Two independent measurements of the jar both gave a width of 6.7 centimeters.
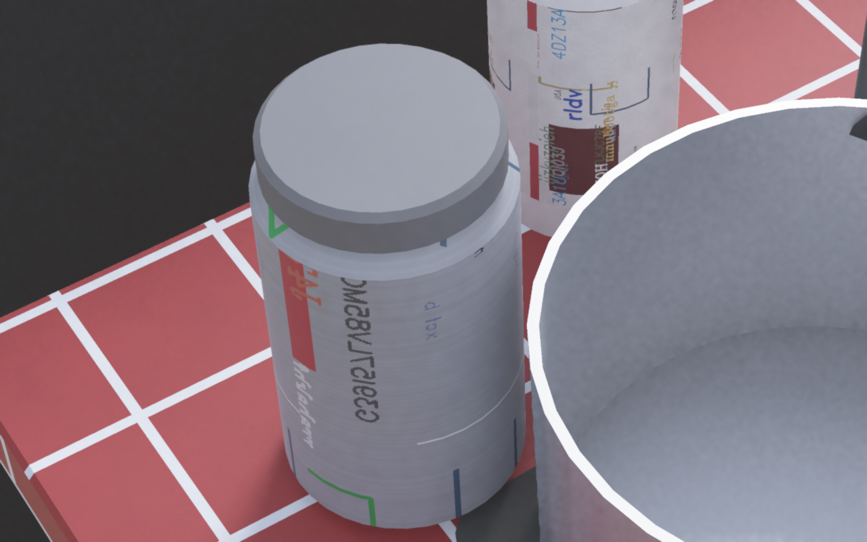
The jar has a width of 6.7 centimeters.
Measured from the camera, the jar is 57.7 centimeters away.
